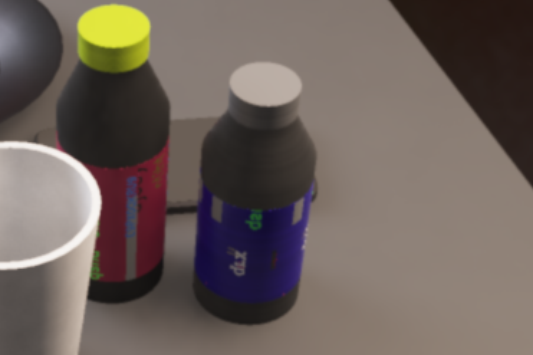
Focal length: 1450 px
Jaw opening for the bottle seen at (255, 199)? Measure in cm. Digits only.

4.9

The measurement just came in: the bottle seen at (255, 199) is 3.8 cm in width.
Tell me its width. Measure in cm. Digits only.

3.8

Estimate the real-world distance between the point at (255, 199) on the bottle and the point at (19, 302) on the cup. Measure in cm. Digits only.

9.1

